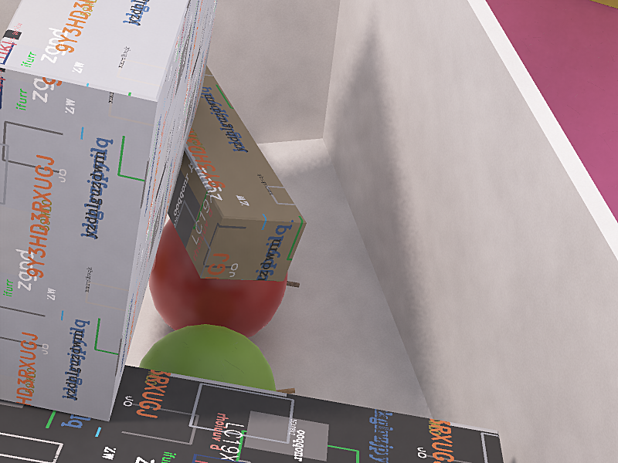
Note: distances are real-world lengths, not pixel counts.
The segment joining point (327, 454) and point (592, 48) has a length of 179.1 centimeters.
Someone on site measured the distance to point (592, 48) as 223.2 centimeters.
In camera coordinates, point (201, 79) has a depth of 68.2 centimeters.
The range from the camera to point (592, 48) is 223.2 centimeters.
